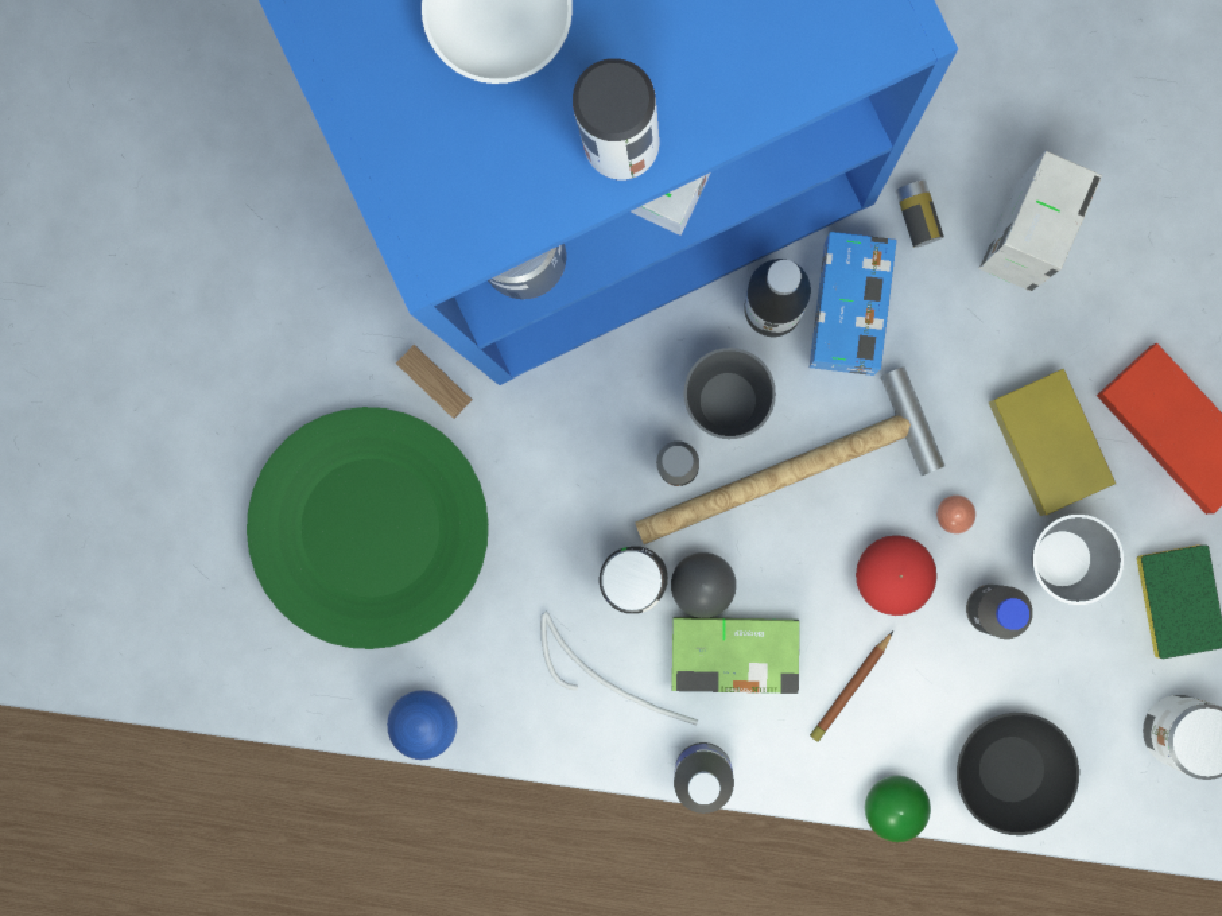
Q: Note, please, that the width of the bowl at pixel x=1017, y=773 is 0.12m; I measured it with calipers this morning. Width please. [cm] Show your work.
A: Actual size = 12.0 cm (as stated)
No estimate is needed, so the answer is 12.0 cm.
